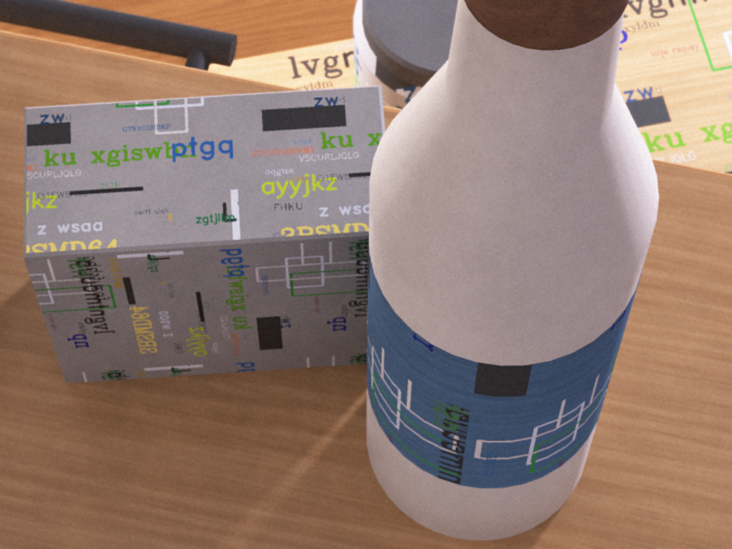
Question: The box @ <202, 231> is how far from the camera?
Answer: Roughly 47.2 cm.

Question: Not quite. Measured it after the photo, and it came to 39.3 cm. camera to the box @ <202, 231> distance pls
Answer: 39.3 cm.

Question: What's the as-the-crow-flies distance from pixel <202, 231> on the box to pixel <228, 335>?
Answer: Roughly 4.4 cm.

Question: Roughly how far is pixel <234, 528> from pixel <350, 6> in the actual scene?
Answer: Roughly 137.6 cm.

